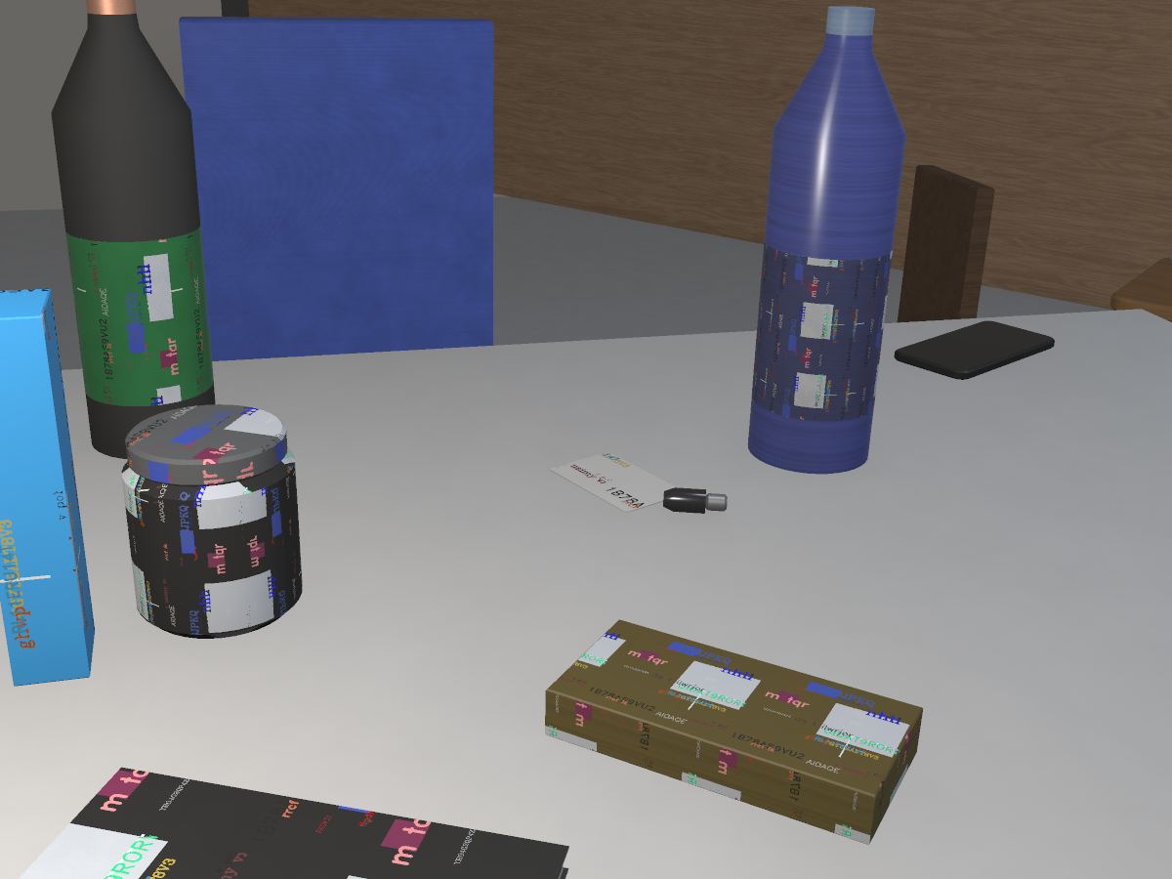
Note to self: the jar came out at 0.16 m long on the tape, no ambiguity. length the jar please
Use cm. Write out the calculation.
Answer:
Physical size ≈ 16.0 cm (as stated)
No estimate is needed, so the answer is 16.0 cm.
